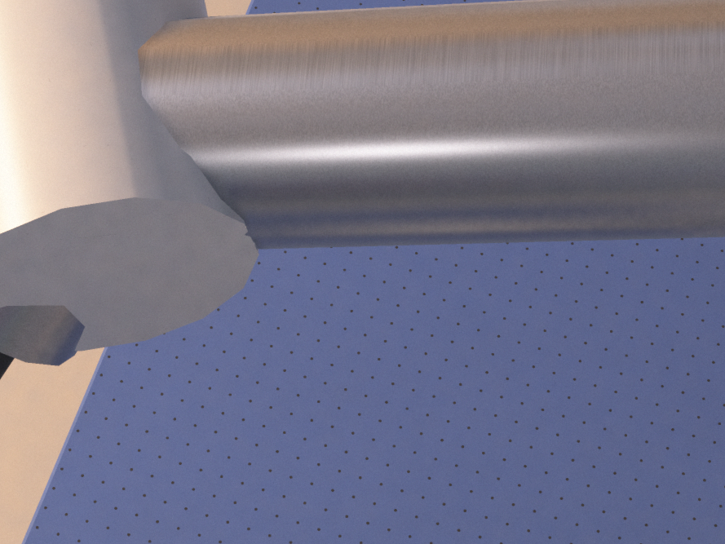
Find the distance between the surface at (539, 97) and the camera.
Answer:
About 67.6 centimetres.
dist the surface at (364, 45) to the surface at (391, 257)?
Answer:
42.8 centimetres or so.
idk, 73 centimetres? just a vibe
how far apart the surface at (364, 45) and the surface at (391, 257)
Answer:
Approximately 42.8 centimetres.
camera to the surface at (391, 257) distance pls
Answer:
Approximately 111.8 centimetres.
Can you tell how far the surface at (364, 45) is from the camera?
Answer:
Approximately 69.6 centimetres.
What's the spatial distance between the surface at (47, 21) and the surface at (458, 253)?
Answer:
It's about 44.4 centimetres.
